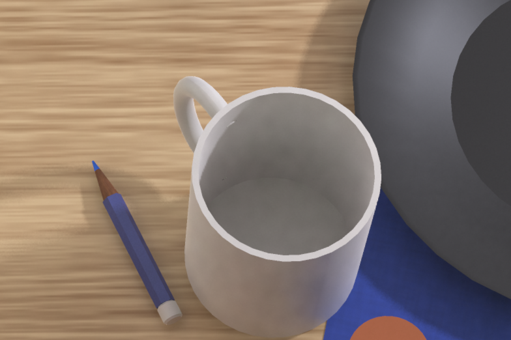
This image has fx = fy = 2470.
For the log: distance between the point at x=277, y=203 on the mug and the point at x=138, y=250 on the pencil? 7 cm
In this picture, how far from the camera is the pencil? 121 cm
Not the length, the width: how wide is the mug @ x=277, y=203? 9 cm
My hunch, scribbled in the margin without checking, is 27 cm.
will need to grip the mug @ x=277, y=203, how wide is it 9 cm
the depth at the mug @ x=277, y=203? 123 cm
